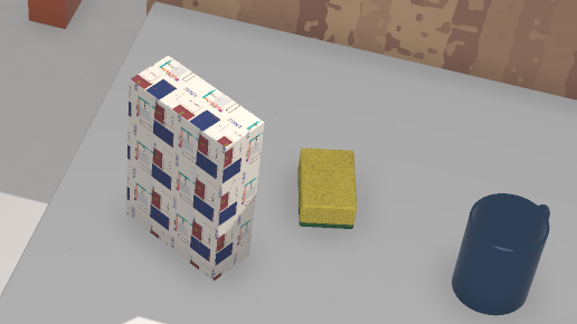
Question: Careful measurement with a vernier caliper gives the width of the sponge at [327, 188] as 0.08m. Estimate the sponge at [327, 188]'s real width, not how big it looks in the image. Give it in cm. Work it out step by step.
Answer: Physical size ≈ 8.0 cm (from the question)
Answer: 8.0 cm
